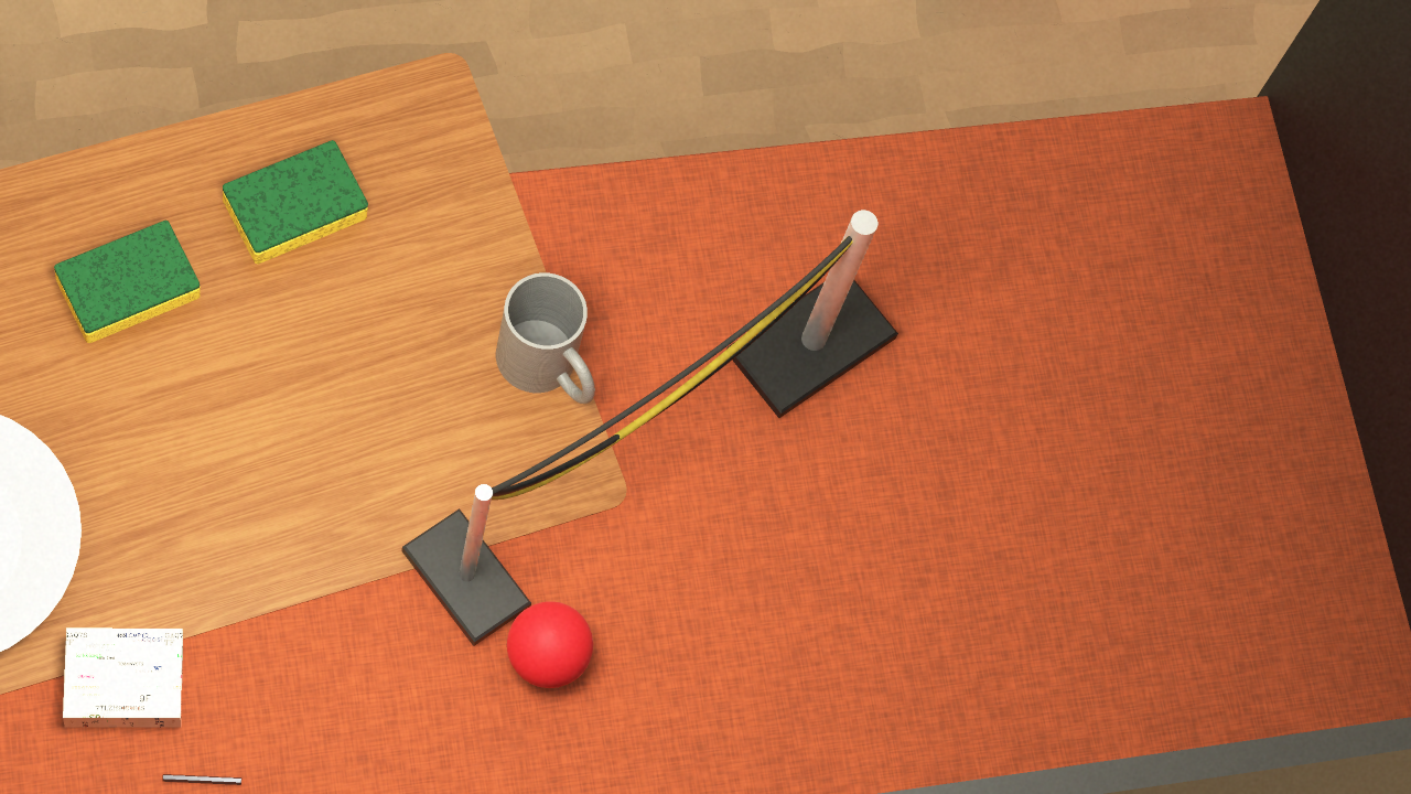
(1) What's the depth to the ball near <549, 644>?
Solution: 2.36m
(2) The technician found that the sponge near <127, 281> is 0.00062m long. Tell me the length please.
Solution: I think there's been a mix-up: it looks like 0.1m, not 0.00062m.
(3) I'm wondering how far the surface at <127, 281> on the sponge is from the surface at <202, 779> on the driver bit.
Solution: 0.41m
